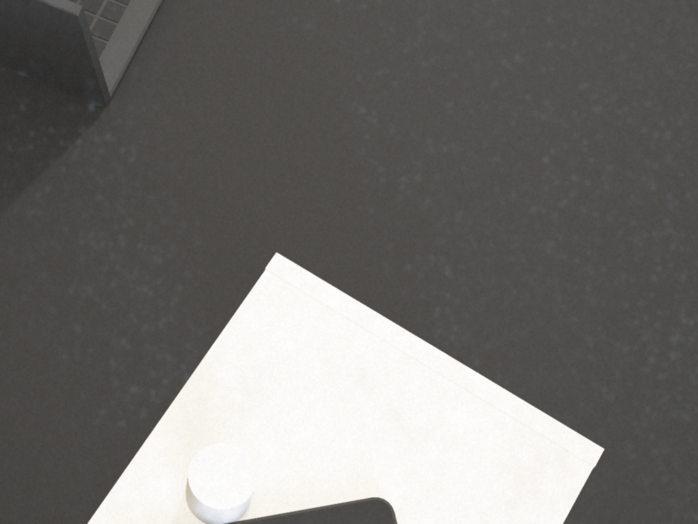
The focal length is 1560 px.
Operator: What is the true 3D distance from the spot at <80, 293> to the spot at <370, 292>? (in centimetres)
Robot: about 21.8 centimeters
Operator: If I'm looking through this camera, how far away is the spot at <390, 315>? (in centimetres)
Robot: about 117.9 centimeters
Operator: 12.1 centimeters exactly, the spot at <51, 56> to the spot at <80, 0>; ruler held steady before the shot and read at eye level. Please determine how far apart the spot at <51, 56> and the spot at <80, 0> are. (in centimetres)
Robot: 12.1 centimeters
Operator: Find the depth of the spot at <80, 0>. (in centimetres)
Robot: about 125.1 centimeters
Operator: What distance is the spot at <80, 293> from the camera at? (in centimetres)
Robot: about 115.5 centimeters
